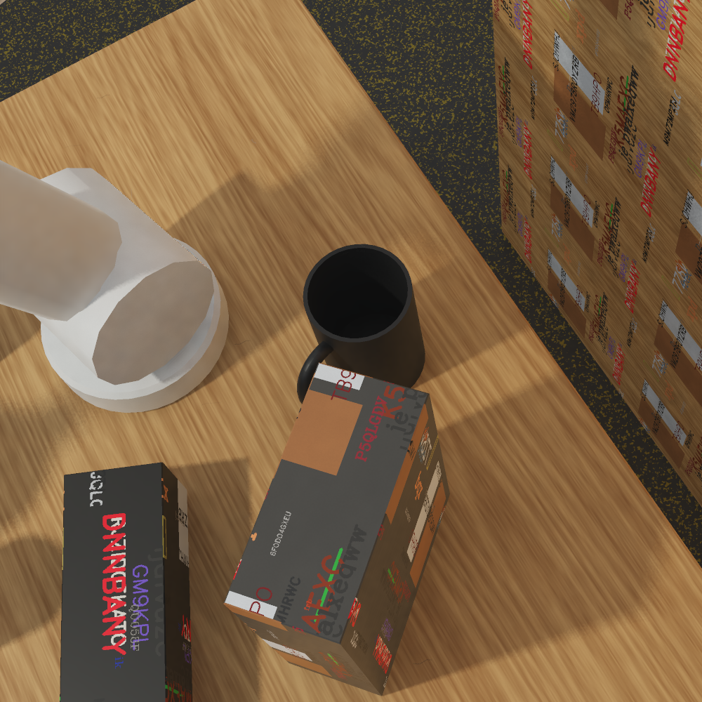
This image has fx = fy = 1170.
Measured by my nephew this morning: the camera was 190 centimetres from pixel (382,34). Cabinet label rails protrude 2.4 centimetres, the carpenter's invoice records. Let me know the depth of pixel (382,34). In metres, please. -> 1.9 metres
